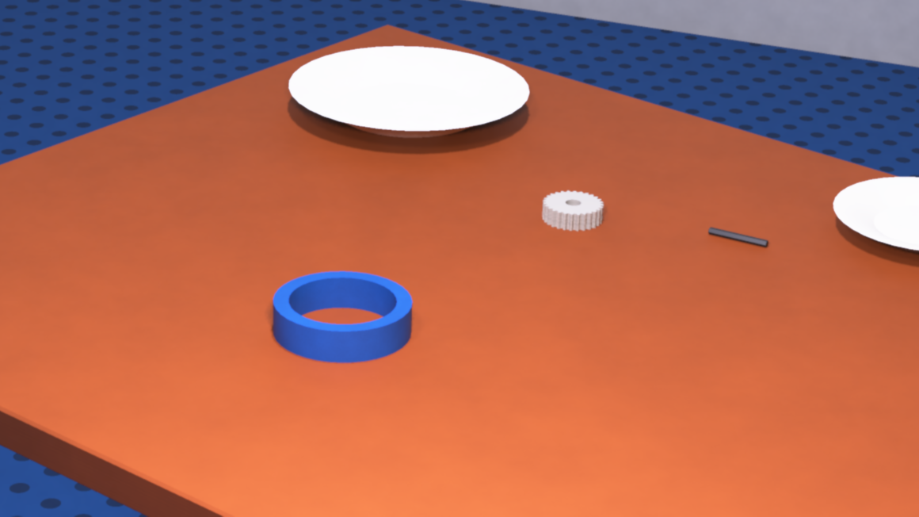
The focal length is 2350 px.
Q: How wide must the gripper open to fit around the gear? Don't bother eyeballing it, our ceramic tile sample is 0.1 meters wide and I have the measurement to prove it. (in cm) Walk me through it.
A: Distance from the camera ~ 183.5 cm
Edge pixels: (543, 209), (602, 212)
Size in pixels = sqrt((602 - 543)**2 + (212 - 209)**2) = 59 px
True size = distance from the camera * size in pixels / focal length = 183.5 * 59 / 2350 = 4.6 cm
